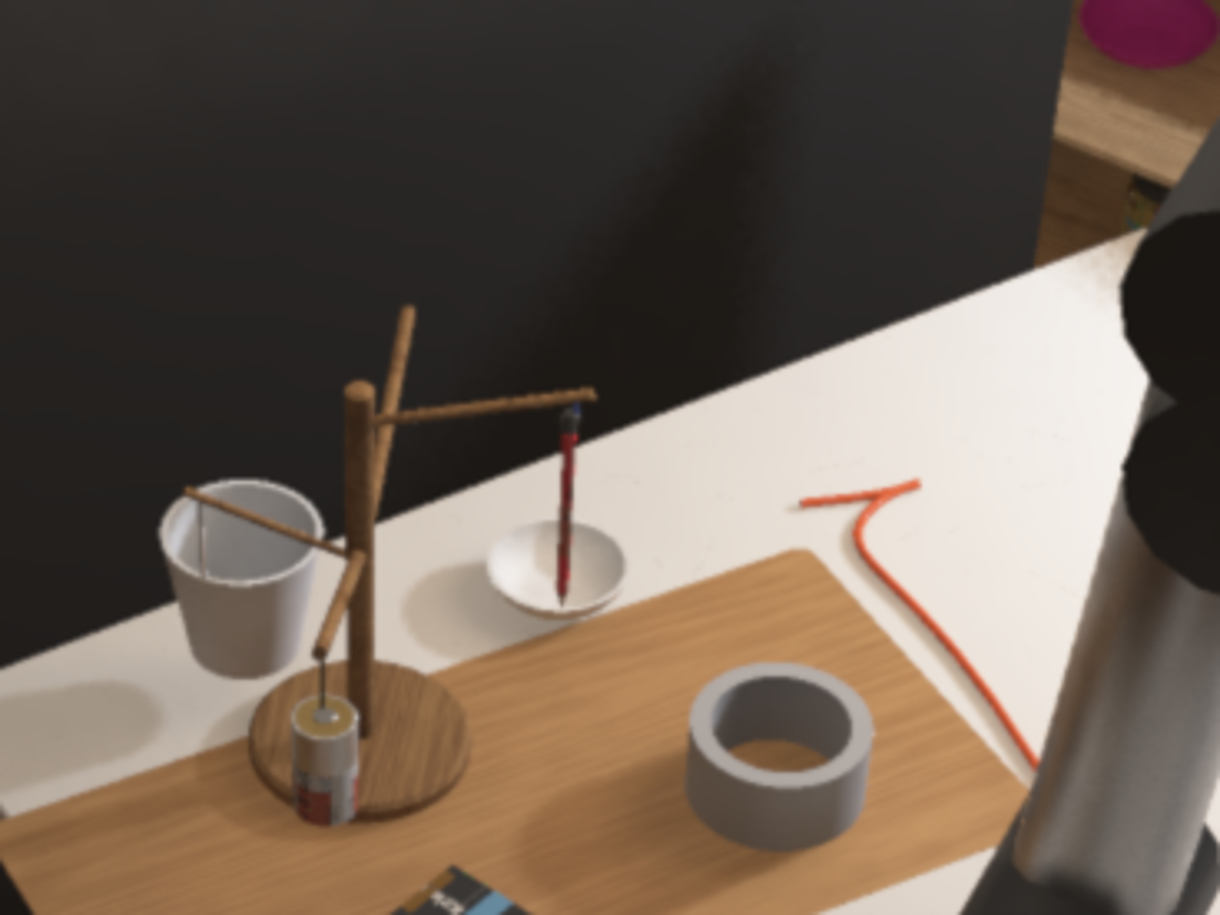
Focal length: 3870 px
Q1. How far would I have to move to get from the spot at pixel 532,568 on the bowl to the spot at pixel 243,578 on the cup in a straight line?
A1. Roughly 0.18 m.

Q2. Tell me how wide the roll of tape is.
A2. 0.09 m

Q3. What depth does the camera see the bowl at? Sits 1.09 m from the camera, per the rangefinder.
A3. The depth is 1.09 m.

